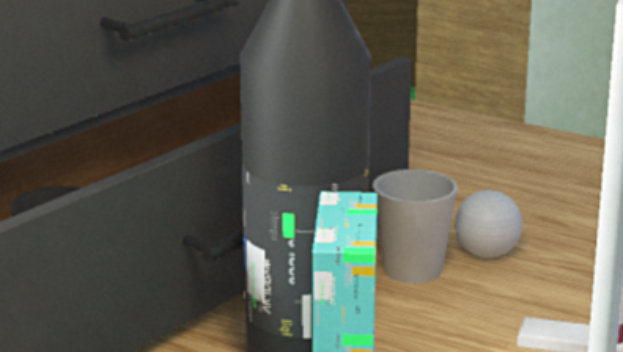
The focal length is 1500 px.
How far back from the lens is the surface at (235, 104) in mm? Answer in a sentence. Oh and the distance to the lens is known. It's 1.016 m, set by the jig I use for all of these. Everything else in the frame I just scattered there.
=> Along the camera's viewing axis, the surface at (235, 104) is 1016 mm out.
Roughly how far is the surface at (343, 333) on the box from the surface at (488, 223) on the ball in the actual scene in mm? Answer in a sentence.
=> In the real scene, the surface at (343, 333) on the box and the surface at (488, 223) on the ball are separated by 243 mm, point to point.
